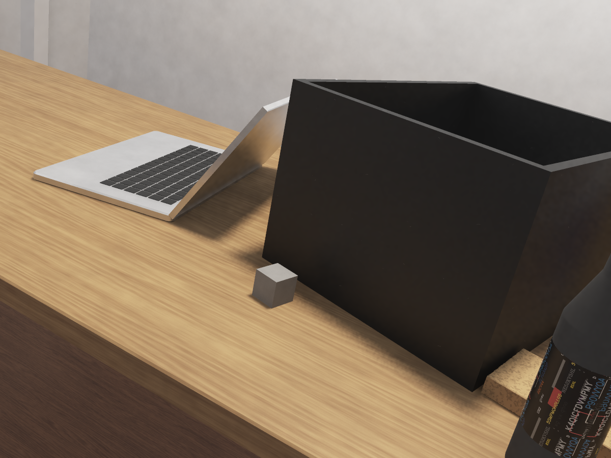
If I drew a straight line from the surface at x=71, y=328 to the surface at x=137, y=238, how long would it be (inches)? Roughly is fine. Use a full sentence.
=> The segment joining the surface at x=71, y=328 and the surface at x=137, y=238 has a length of 7 in.
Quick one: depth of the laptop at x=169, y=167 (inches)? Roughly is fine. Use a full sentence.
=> The depth of the laptop at x=169, y=167 is 37 in.
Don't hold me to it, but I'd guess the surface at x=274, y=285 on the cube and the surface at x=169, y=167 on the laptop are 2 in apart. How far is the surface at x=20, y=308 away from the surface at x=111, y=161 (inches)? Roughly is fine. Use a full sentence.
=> In the real scene, the surface at x=20, y=308 and the surface at x=111, y=161 are separated by 15 in, point to point.
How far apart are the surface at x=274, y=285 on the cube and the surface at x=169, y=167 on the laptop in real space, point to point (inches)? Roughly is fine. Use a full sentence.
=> Measured in 3D, the distance from the surface at x=274, y=285 on the cube to the surface at x=169, y=167 on the laptop is 15 in.
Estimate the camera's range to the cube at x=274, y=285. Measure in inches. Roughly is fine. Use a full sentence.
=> The camera depth at the cube at x=274, y=285 is 25 in.
